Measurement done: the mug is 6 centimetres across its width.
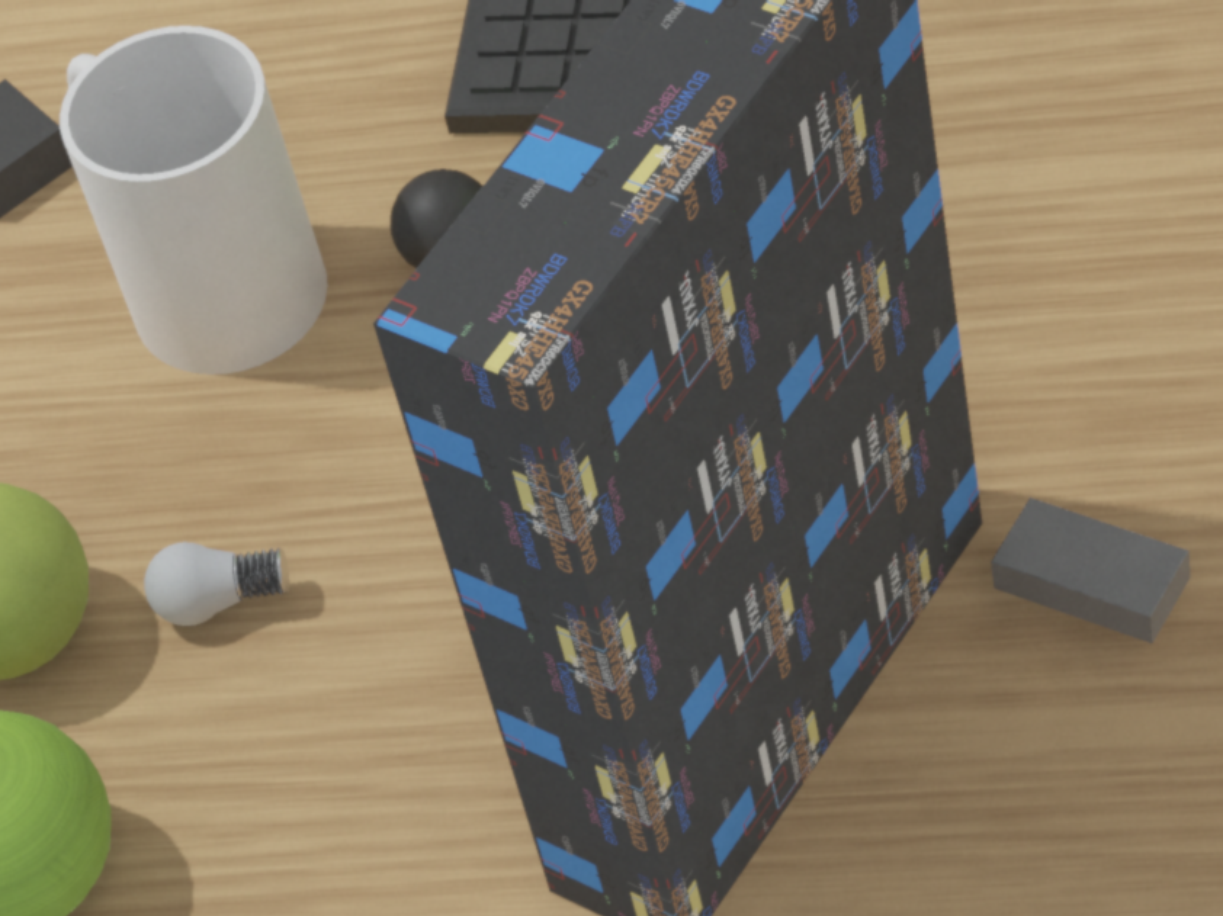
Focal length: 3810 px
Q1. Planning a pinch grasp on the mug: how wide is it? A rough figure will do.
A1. 6 centimetres

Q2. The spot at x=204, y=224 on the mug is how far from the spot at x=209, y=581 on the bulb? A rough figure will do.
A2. around 11 centimetres

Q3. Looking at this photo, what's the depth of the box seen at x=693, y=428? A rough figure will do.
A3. around 89 centimetres

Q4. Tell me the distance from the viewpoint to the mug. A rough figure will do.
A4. around 111 centimetres

